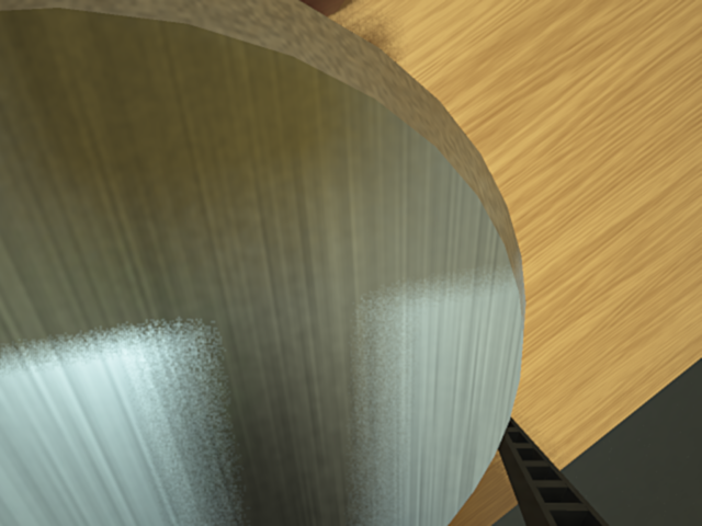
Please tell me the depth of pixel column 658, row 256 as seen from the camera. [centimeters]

approximately 22.6 cm

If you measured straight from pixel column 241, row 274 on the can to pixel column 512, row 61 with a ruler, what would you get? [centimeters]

approximately 17.8 cm

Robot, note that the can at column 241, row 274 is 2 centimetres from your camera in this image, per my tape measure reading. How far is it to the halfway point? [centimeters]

1 cm

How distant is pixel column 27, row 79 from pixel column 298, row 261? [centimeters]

approximately 1.5 cm

